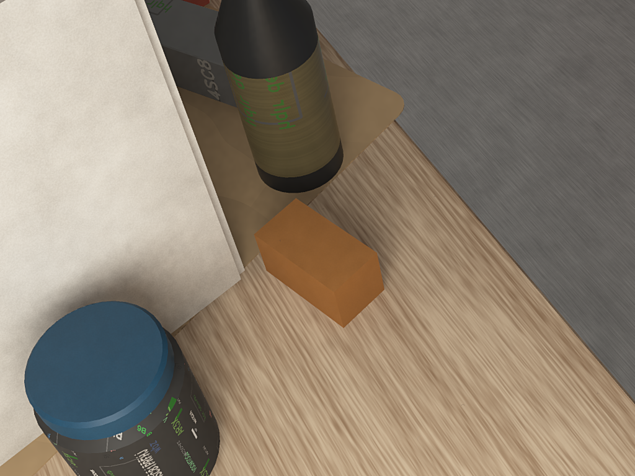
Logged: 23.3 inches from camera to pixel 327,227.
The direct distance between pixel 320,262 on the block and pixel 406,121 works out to 38.7 inches.
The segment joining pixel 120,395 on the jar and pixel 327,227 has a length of 6.7 inches.
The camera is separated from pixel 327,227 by 23.3 inches.
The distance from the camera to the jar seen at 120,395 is 18.6 inches.
